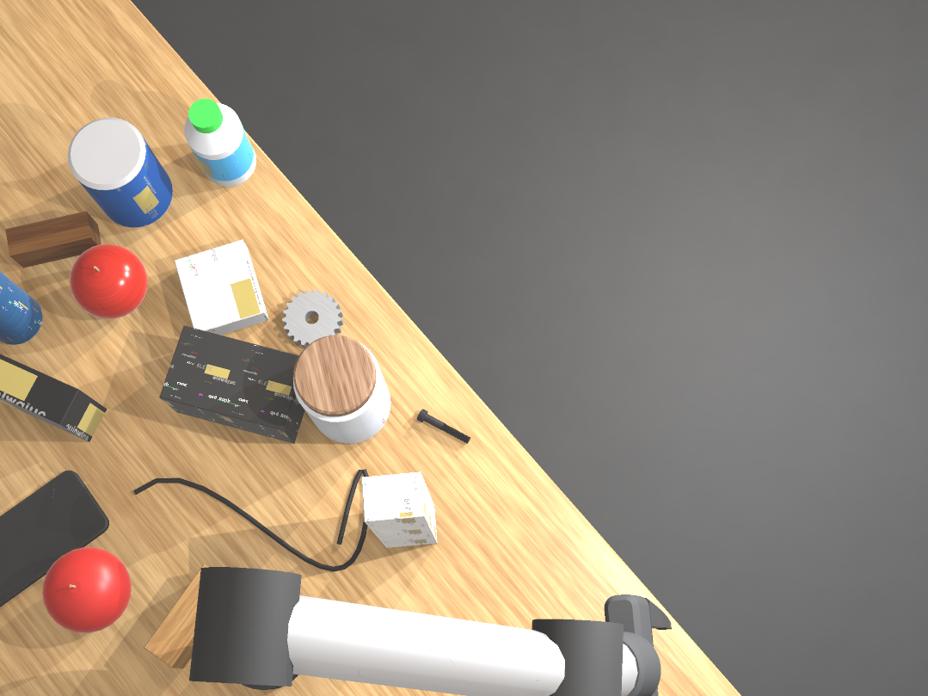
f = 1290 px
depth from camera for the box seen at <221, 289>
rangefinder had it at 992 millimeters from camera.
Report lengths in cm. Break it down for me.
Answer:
Distance from the camera ≈ 99.2 cm (your figure)
So the depth is 99.2 cm.
